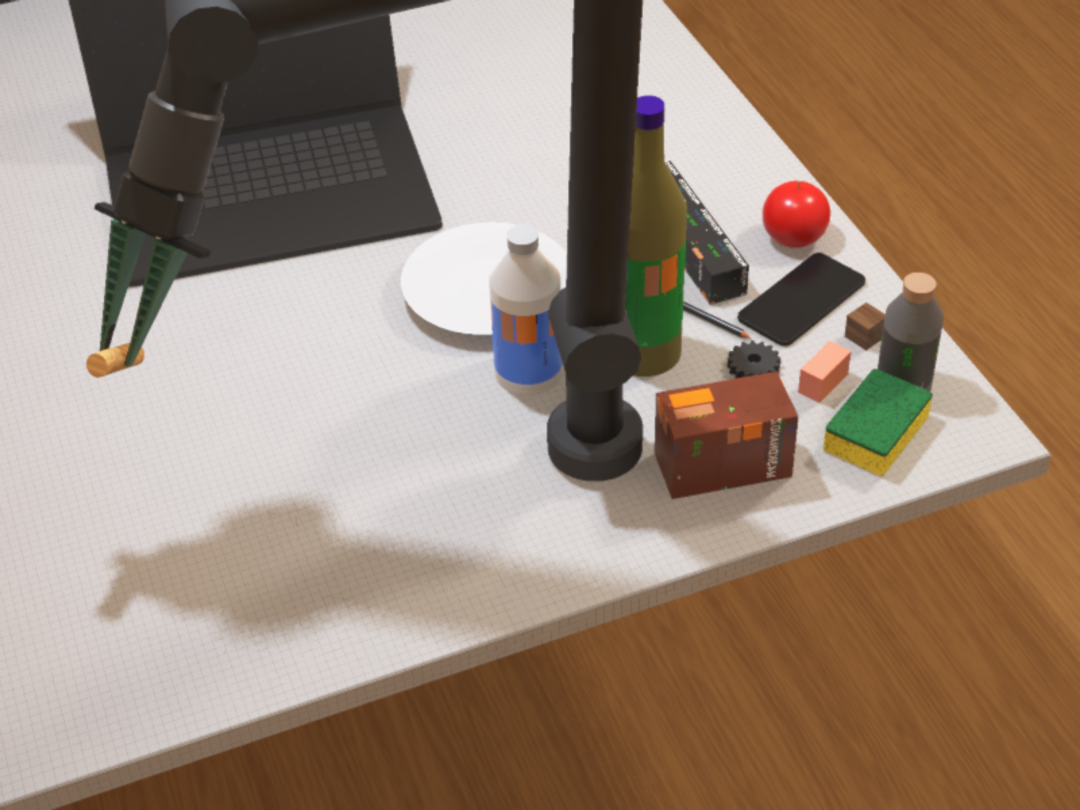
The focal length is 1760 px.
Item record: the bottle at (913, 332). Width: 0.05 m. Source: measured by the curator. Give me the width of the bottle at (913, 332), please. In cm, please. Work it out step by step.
True size ≈ 5.0 cm (given)
No estimate is needed, so the answer is 5.0 cm.
